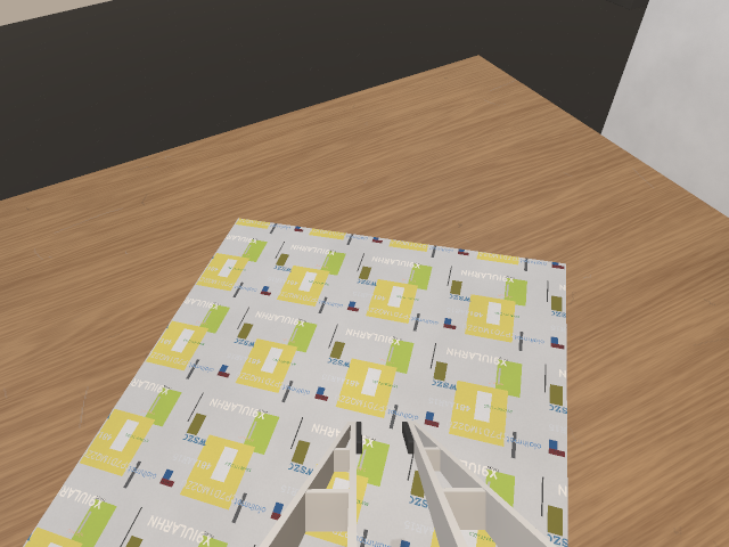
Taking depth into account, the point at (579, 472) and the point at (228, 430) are 15.4 cm apart.
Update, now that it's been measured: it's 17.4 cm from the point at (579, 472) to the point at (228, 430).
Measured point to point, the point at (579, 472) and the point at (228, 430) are 17.4 cm apart.
